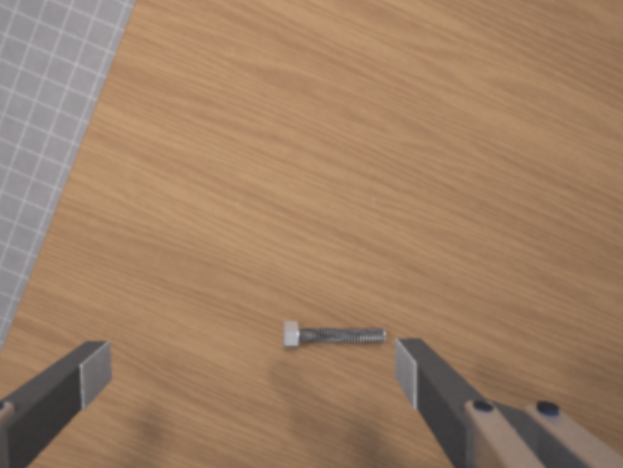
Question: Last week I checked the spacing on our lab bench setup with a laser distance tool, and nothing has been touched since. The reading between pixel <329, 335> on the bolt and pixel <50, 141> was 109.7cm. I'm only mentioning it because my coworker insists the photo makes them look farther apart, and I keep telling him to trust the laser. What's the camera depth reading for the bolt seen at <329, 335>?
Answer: 36.6cm from the camera.

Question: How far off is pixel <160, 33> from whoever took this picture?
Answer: The camera is 33.9cm from pixel <160, 33>.

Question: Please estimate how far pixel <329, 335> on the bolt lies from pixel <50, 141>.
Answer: It comes to 109.7cm.

